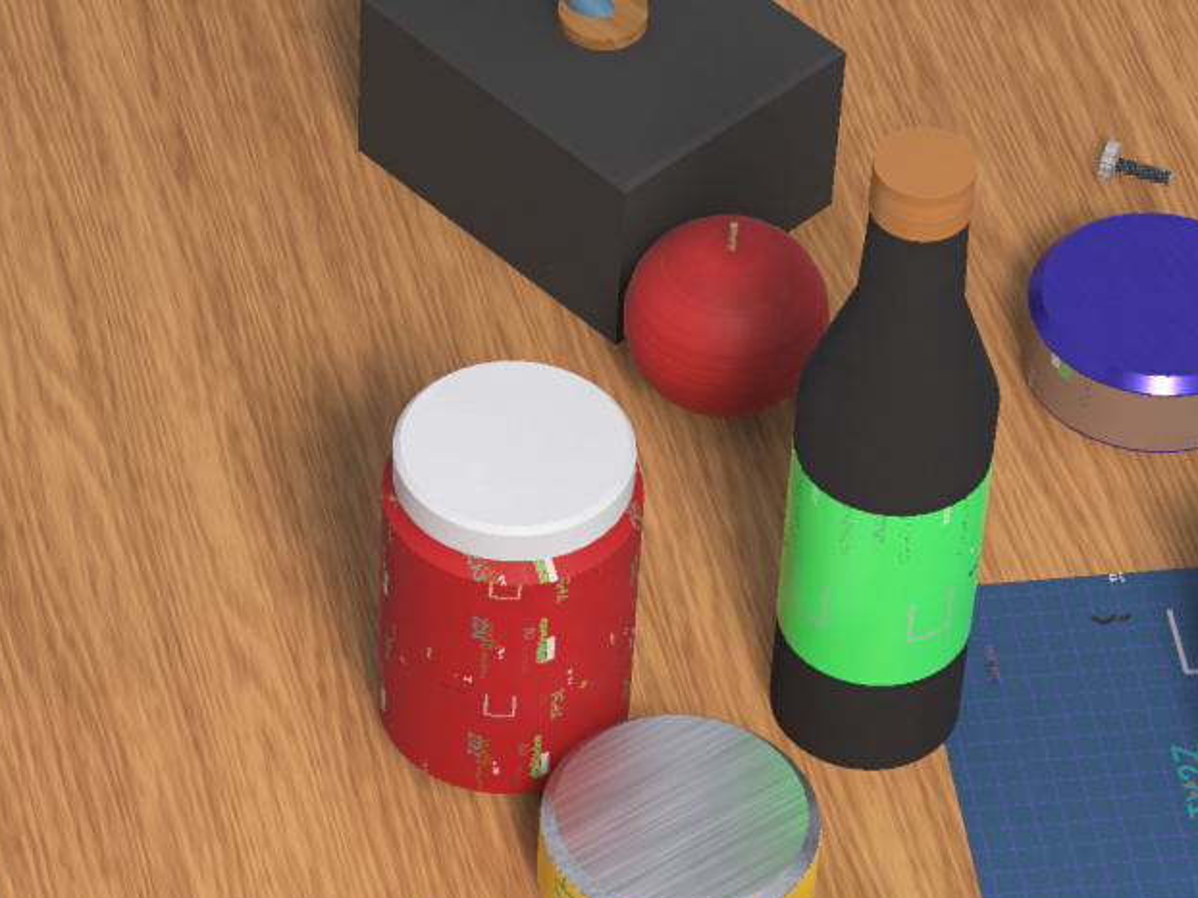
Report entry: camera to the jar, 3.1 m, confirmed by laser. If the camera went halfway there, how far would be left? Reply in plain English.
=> It works out to 1.55 m.
